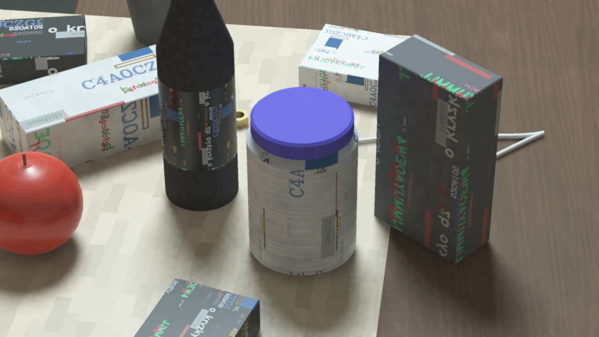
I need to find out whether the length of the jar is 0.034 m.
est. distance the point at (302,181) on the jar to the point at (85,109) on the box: 0.244 m
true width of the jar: 0.081 m
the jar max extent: 0.143 m
